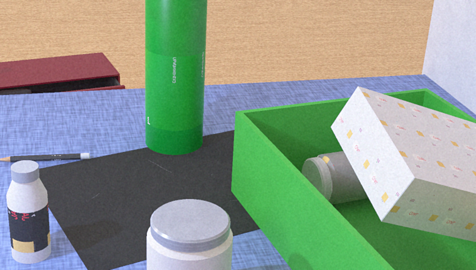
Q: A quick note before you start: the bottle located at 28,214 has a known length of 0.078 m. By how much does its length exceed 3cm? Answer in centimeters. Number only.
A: 4.8
